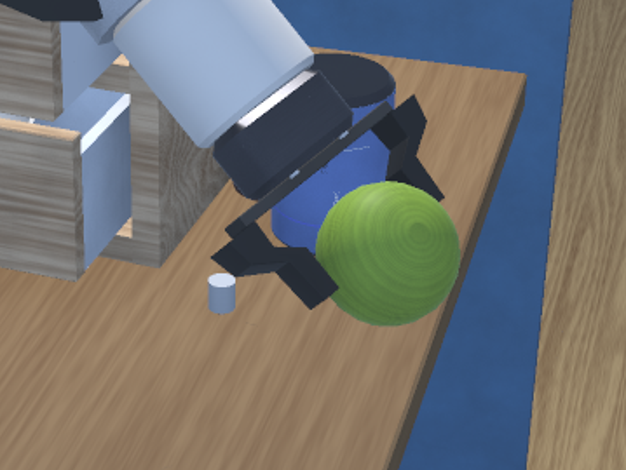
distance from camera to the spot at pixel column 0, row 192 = 1145 mm
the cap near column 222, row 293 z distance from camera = 1163 mm
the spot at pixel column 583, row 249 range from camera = 2582 mm
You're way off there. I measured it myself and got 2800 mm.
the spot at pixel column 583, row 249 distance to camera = 2800 mm
